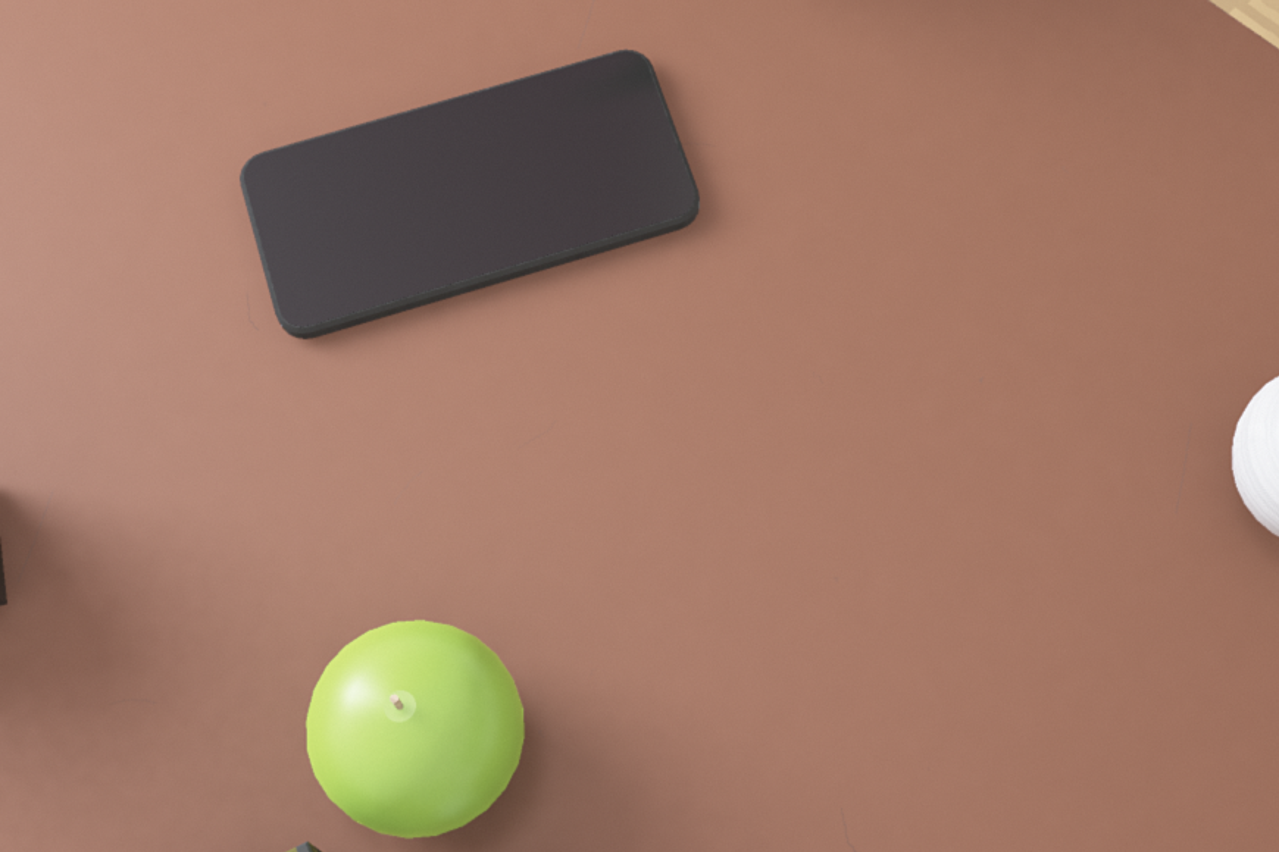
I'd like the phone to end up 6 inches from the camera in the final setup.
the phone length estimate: 6 inches
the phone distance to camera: 27 inches
